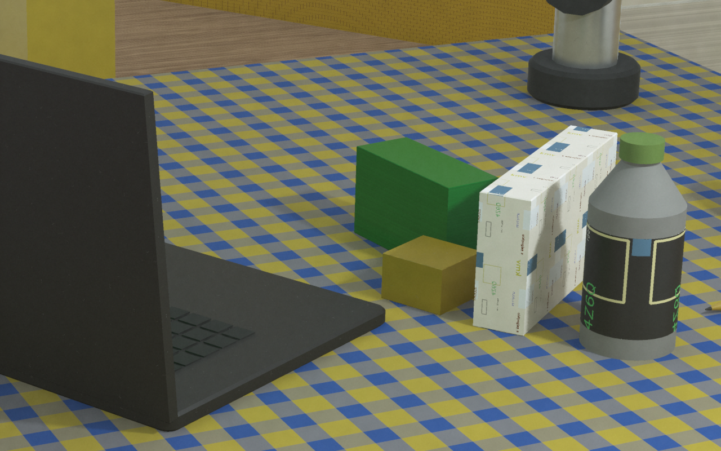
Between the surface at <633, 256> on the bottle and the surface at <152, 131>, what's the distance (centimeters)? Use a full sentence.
Measured point to point, the surface at <633, 256> on the bottle and the surface at <152, 131> are 36 cm apart.
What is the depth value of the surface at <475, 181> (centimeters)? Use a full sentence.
The surface at <475, 181> has a depth from the camera of 159 cm.
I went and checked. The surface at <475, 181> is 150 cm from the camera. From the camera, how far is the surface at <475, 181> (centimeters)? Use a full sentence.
In camera coordinates, the surface at <475, 181> has a depth of 150 cm.
